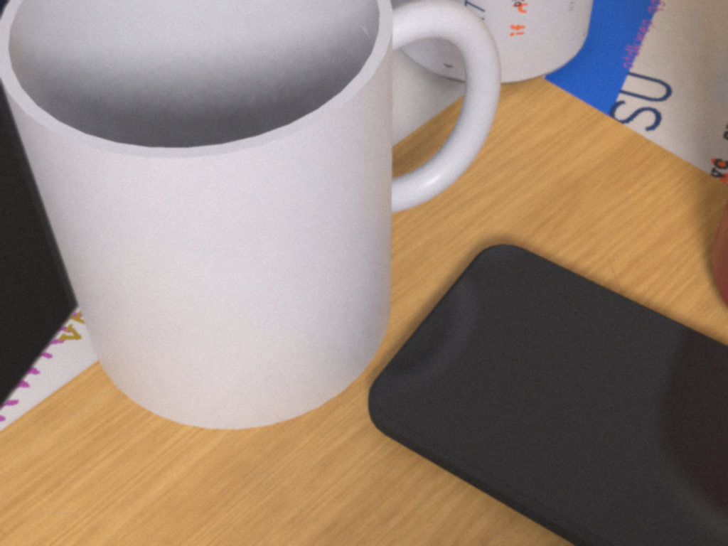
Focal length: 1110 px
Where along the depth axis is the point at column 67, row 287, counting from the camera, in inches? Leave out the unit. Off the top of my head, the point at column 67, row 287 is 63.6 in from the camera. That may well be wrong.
59.1
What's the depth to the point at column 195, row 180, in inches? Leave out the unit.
9.1
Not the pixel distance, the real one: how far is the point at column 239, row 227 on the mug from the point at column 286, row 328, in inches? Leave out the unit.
1.6
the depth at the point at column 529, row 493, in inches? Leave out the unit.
11.1
